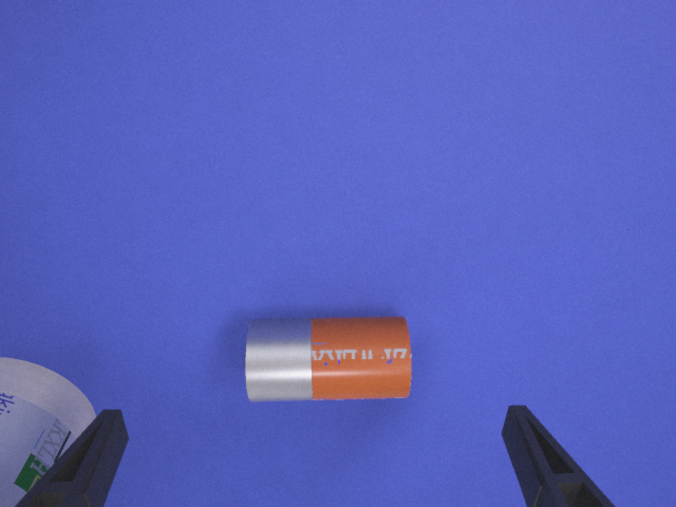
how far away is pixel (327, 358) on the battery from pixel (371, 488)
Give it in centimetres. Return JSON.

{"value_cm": 10}

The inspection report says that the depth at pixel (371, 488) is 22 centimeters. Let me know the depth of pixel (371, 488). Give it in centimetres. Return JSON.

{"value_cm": 22}

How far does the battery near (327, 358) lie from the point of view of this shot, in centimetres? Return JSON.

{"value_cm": 15}

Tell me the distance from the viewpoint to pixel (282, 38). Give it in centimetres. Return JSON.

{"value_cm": 13}

